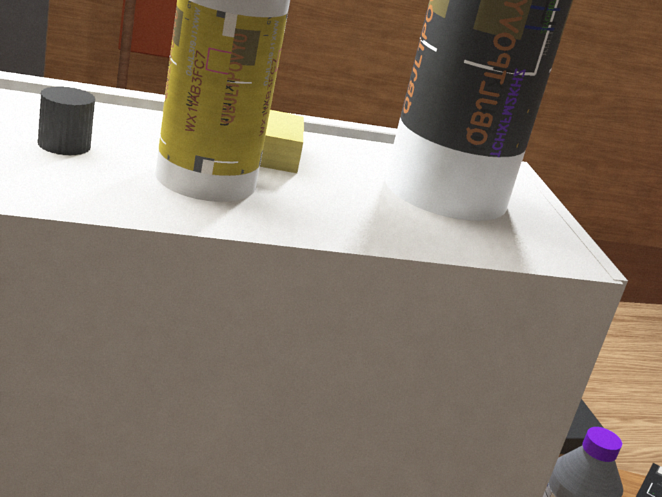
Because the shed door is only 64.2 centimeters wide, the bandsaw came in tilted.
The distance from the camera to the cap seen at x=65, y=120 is 49.4 centimeters.
